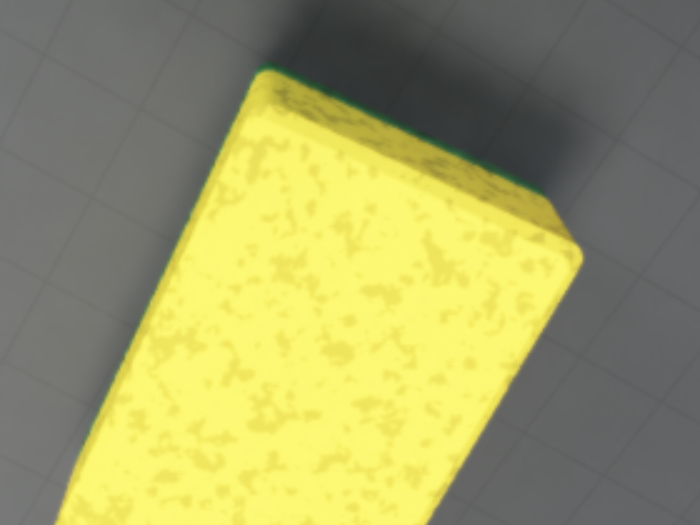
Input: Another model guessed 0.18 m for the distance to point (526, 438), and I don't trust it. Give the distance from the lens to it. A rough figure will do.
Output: About 0.24 m.
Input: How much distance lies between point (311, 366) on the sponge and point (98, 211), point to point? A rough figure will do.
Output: About 0.05 m.
